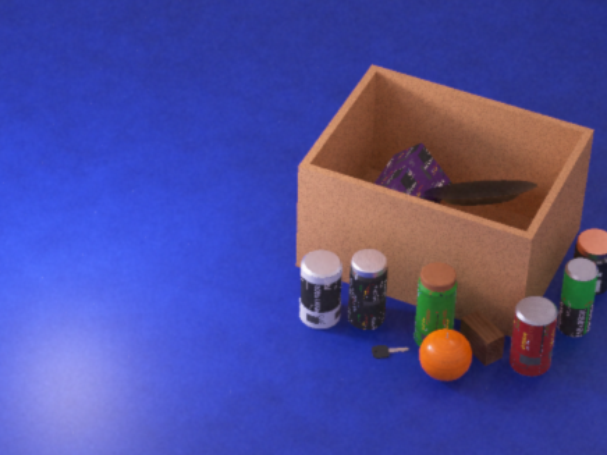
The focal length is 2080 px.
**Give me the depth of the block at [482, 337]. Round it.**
~3.3 m.

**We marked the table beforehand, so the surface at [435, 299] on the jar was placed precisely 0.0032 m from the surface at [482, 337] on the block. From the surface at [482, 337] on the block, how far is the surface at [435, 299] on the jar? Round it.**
0.0032 m can't be right. It looks like about 0.1 m.

